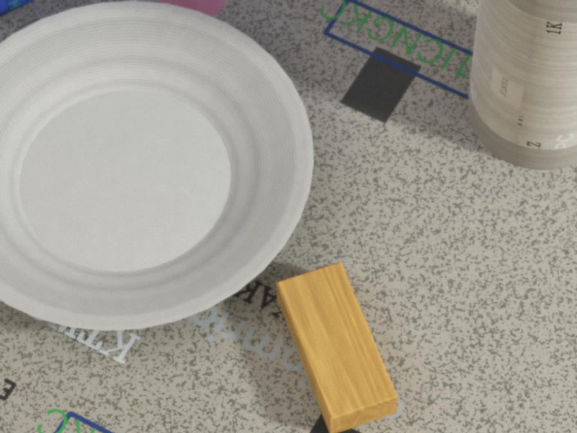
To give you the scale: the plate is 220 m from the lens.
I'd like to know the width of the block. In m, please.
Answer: 0.027 m.
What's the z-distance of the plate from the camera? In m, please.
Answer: Roughly 0.718 m. The 220 m figure must have the wrong number or unit.
